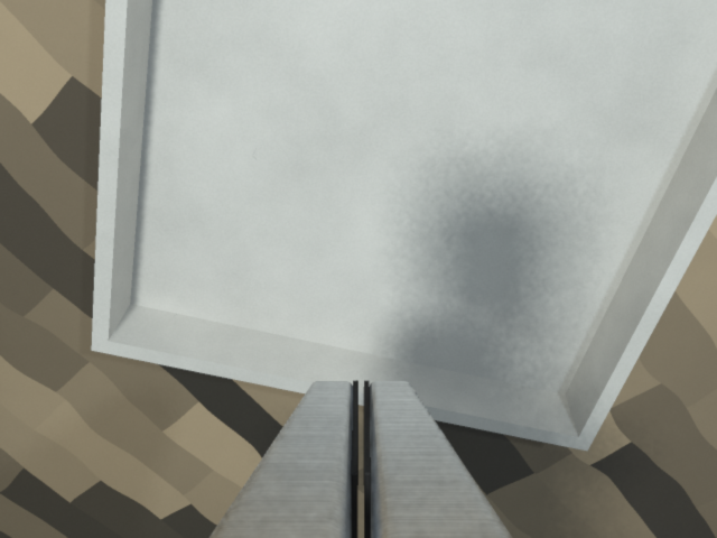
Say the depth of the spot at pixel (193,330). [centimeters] 28.1 centimeters
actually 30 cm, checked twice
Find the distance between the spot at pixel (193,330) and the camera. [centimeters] 30 centimeters
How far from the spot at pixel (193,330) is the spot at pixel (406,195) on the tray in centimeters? 10.8 centimeters
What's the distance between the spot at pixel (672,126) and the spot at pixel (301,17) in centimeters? 13.9 centimeters
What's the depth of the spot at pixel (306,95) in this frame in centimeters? 25.6 centimeters
